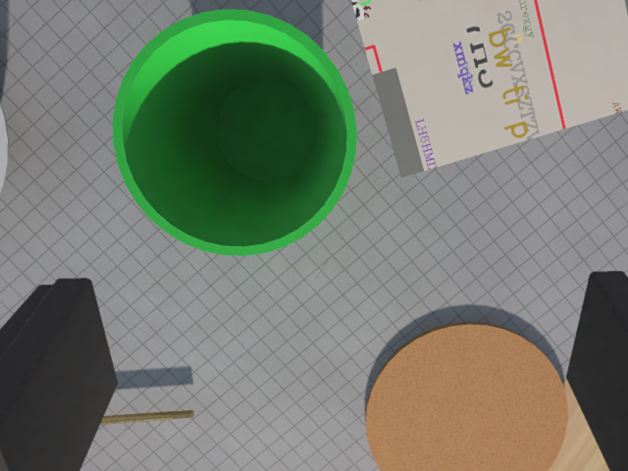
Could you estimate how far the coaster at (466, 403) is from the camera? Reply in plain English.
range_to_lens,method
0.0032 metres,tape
Roughly 0.299 metres. The 0.0032 metres figure must have the wrong number or unit.
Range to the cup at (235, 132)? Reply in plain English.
It's about 0.277 metres away.
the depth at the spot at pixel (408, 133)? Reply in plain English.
The depth is 0.279 metres.
